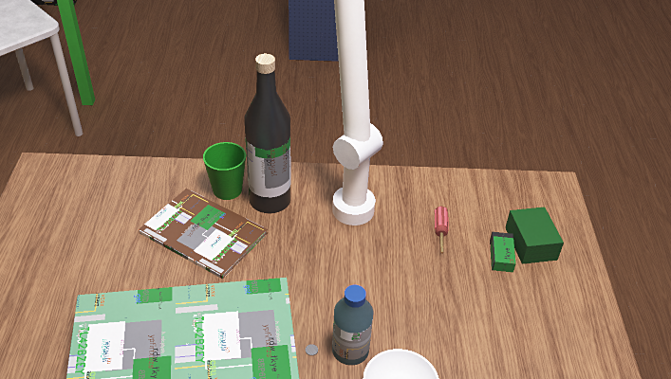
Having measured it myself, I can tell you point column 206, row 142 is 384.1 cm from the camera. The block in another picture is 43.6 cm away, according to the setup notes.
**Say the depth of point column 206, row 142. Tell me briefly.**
Point column 206, row 142 sits 384.1 cm from the camera.

